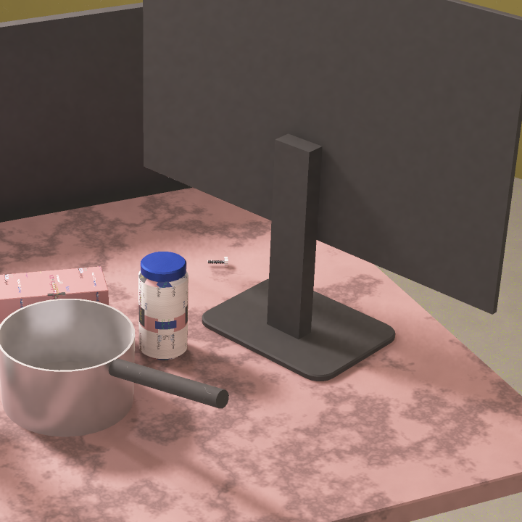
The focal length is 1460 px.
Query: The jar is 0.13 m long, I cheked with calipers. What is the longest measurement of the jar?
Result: 0.13 m
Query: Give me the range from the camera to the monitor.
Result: Around 1.65 m
